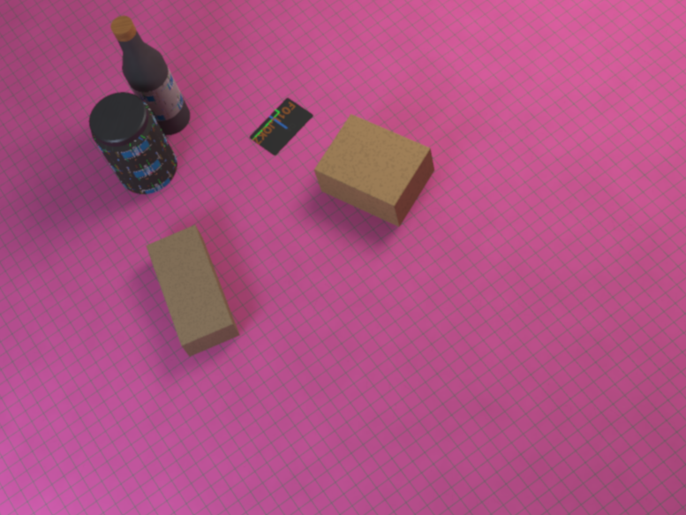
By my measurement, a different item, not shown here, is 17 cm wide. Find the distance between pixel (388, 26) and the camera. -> 185 cm
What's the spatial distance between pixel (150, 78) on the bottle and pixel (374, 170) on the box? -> 34 cm
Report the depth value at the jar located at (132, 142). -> 167 cm
